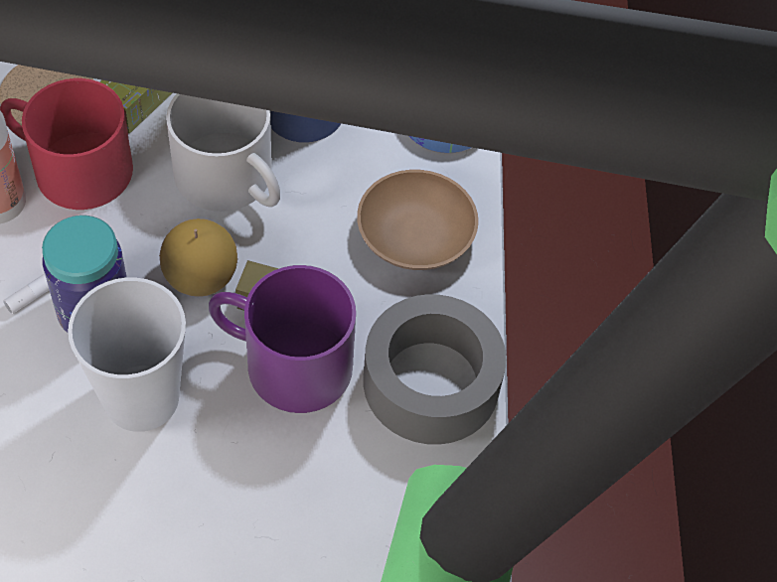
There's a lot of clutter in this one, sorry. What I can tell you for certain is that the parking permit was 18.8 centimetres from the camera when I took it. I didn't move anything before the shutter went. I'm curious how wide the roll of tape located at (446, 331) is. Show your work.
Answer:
Depth ≈ 109.4 cm
Edges: (364, 359), (502, 379)
Apparent size = √((502 − 364)² + (379 − 359)²) = 139 px
Focal length ≈ 1370 px
Actual size = depth × apparent size ÷ focal length = 109.4 × 139 ÷ 1370 = 11.1 cm
